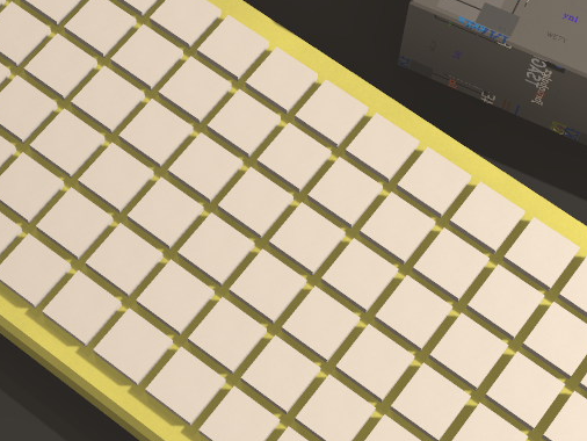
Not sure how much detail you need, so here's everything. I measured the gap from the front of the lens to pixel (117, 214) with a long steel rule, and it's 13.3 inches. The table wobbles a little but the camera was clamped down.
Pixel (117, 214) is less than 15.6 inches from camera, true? Yep.
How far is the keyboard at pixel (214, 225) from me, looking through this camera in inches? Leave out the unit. 13.2
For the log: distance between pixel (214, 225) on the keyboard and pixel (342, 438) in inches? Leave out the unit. 2.2
